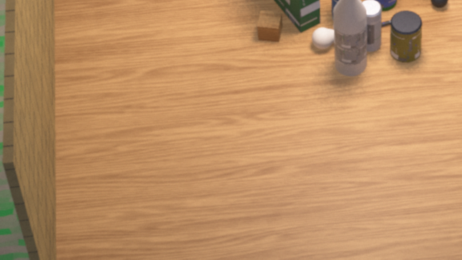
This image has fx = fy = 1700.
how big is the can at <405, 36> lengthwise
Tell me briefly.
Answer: Estimated 0.12 meters.
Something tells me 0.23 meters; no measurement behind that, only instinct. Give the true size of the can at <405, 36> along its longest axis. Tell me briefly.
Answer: About 0.12 meters, I think.
